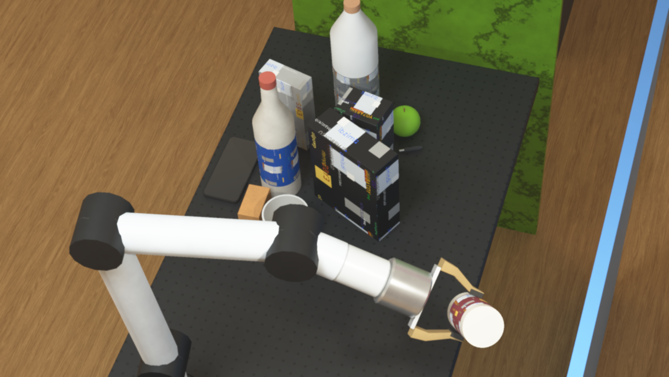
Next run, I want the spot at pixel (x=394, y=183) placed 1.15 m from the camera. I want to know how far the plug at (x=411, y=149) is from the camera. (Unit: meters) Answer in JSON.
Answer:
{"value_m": 2.6}
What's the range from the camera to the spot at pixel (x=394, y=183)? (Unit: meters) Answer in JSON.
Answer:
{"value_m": 2.39}
